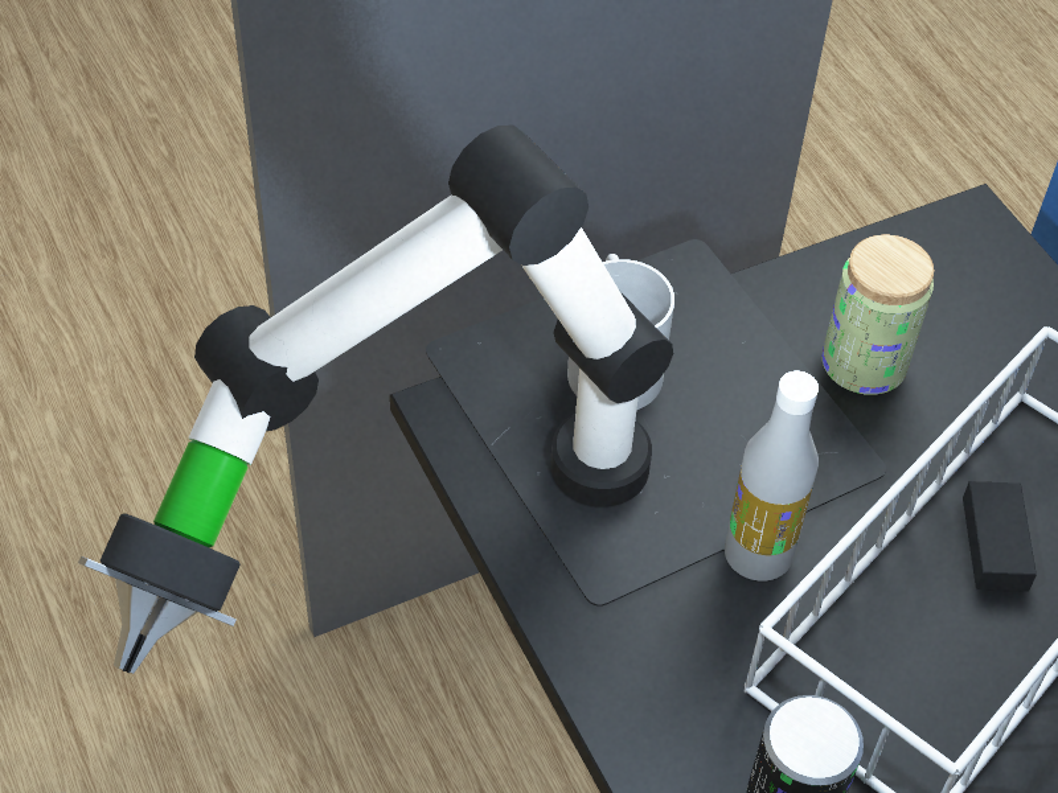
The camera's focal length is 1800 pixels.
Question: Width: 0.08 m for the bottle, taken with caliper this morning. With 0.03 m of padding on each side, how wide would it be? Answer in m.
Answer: 0.14 m.

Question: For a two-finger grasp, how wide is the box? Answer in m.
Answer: ~0.07 m.

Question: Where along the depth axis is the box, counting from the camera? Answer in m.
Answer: ~2.11 m.

